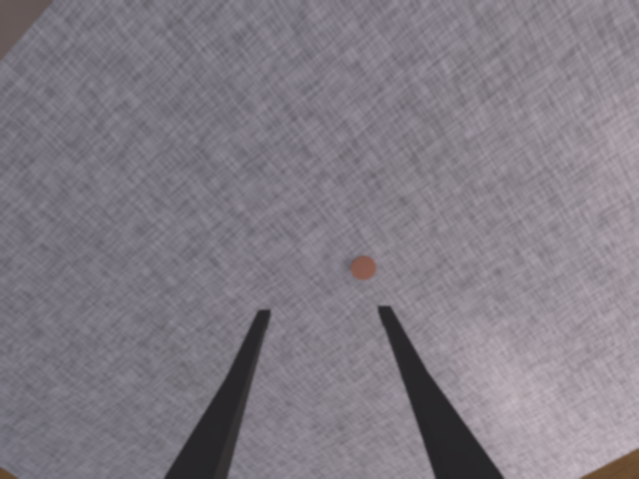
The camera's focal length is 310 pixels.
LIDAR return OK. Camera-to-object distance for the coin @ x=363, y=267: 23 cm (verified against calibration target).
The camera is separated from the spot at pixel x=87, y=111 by 20 cm.
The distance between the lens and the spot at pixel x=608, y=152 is 21 cm.
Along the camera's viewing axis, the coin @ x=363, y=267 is 23 cm out.
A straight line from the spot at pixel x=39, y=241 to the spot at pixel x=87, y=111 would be 10 cm long.
